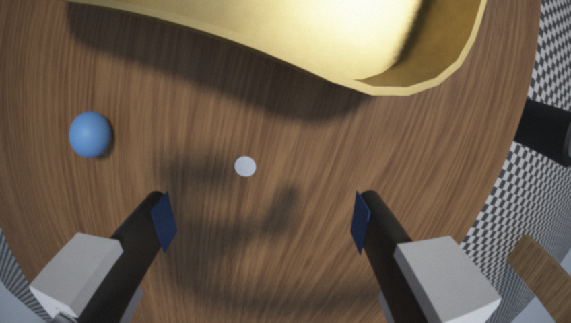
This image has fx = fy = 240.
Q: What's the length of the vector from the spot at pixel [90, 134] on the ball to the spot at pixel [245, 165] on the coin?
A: 13.9 cm
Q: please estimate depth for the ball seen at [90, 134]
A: 15.2 cm
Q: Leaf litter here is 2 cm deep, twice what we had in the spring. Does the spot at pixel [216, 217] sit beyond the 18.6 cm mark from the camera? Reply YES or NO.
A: YES
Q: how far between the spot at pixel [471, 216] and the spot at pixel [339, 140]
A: 21.1 cm
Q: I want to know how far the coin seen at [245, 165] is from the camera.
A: 20 cm
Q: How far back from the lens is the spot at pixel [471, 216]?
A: 23.2 cm
